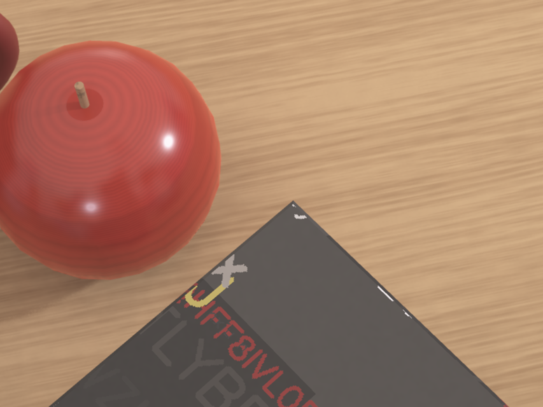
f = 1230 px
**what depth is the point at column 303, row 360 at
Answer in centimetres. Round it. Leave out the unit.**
20

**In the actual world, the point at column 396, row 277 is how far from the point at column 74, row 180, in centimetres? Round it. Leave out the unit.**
11

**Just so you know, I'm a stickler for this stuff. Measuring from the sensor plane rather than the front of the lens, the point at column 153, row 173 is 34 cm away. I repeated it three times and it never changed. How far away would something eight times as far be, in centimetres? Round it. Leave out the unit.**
272

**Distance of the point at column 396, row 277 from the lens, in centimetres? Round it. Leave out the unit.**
39

